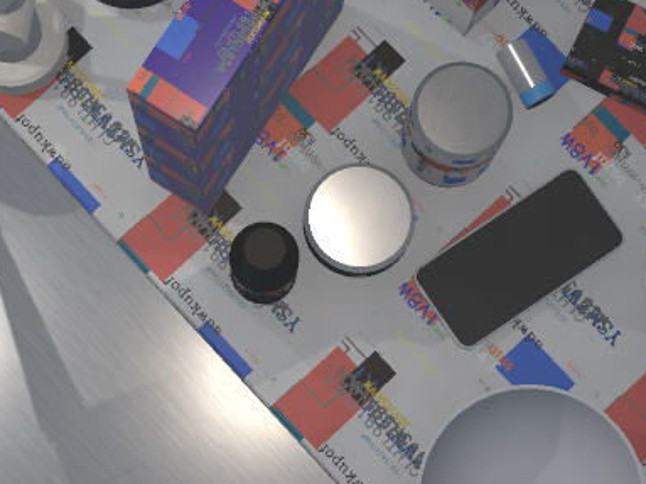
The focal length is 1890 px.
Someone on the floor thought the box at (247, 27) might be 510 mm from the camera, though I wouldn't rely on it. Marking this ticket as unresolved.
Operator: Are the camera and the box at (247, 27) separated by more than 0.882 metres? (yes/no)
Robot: Yes
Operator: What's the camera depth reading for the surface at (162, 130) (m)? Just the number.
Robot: 1.237
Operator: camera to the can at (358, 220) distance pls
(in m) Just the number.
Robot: 1.432
